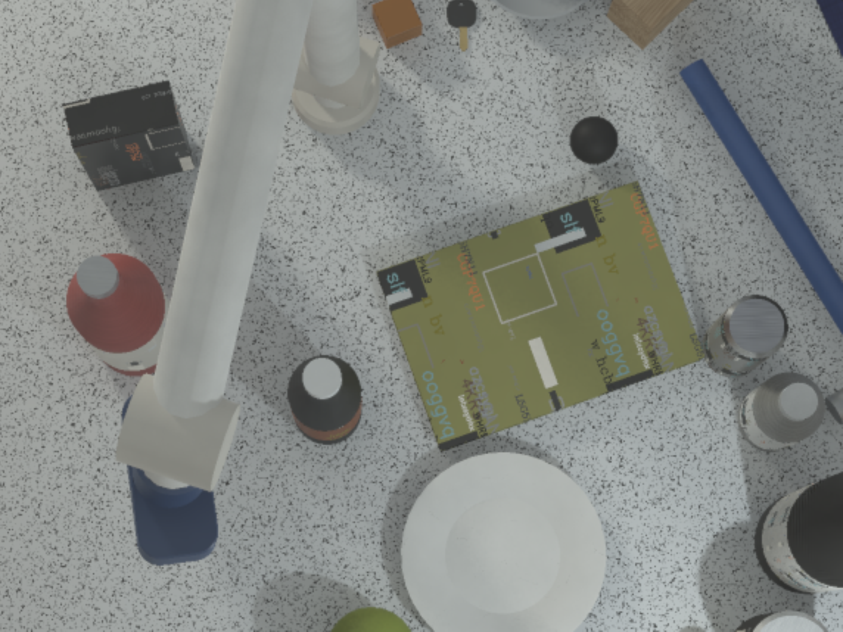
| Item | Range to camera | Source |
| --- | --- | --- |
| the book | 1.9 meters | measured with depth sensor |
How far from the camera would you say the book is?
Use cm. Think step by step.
Distance = 190.0 cm (given)
Answer: 190.0 cm
